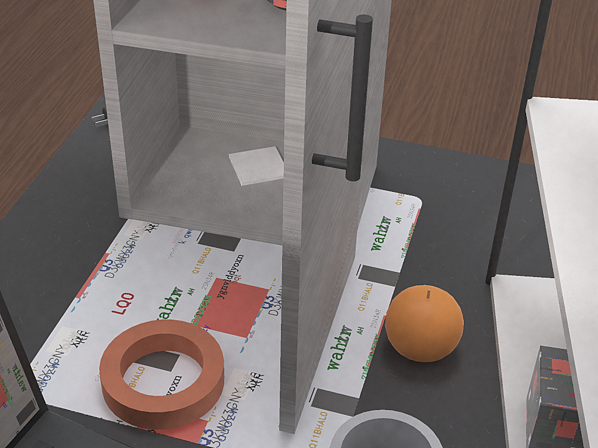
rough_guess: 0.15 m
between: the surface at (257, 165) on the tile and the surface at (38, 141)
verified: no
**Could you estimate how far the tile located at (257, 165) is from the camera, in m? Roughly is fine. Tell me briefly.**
The depth of the tile located at (257, 165) is 1.16 m.

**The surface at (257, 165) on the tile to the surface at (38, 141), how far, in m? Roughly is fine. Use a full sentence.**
The Euclidean distance from the surface at (257, 165) on the tile to the surface at (38, 141) measures 1.3 m.

